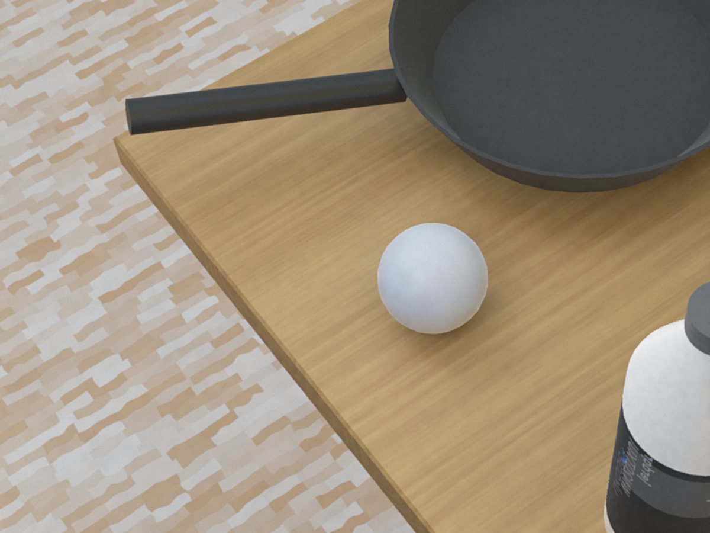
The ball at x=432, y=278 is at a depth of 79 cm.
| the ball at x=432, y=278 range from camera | 79 cm |
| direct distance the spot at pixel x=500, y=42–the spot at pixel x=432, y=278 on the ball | 23 cm |
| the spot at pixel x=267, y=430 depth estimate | 166 cm |
